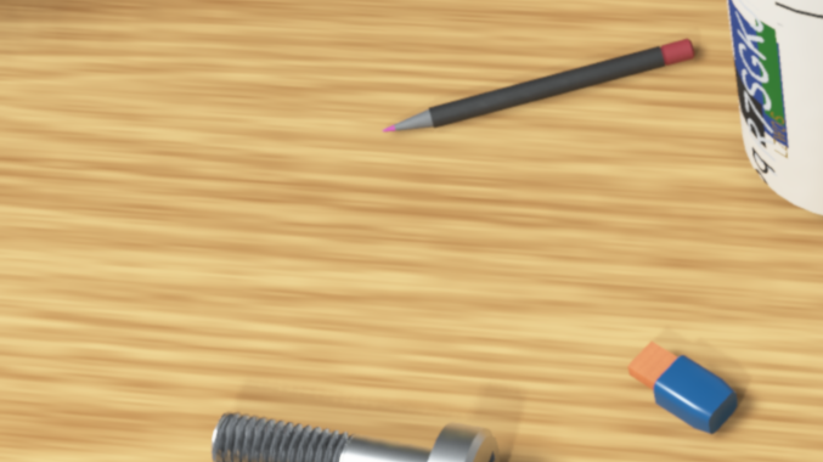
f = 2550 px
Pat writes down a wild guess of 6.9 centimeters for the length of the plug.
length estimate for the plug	3.7 centimeters
